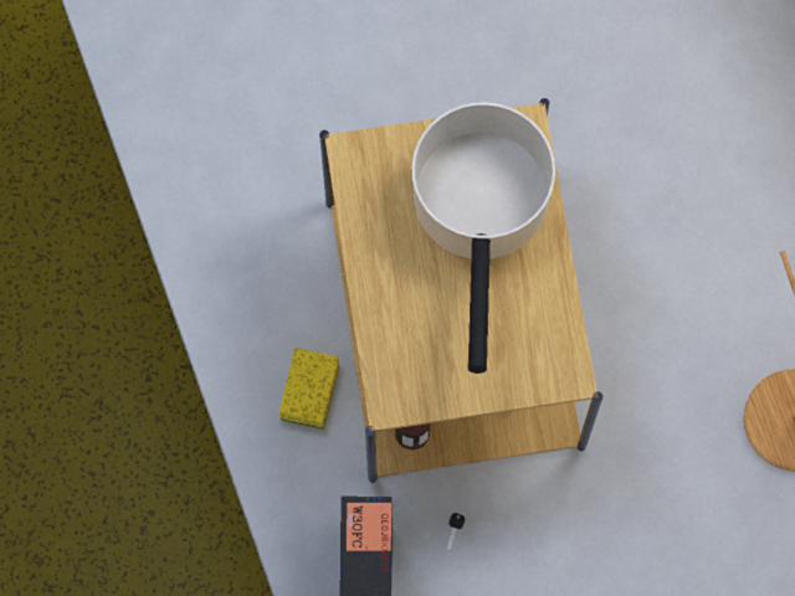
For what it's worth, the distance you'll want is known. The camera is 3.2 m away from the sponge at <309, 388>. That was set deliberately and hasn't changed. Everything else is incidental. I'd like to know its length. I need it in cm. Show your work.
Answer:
Distance from the camera = 320.0 cm, as given
Endpoints: (300, 424), (317, 353)
Span in pixels = sqrt((317 - 300)**2 + (424 - 353)**2) = 73 px
Focal length ~ 2460 px
Physical span = distance from the camera * span in pixels / focal length = 320.0 * 73 / 2460 = 9.5 cm
